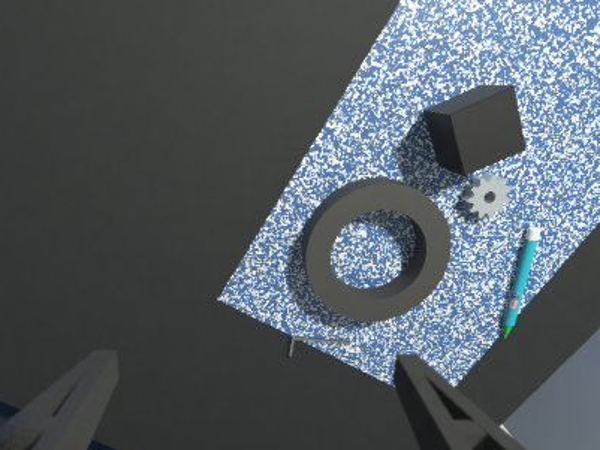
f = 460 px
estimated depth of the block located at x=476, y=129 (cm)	32.1
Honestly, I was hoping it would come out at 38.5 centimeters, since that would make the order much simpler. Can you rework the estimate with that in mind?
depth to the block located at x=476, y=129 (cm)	32.1
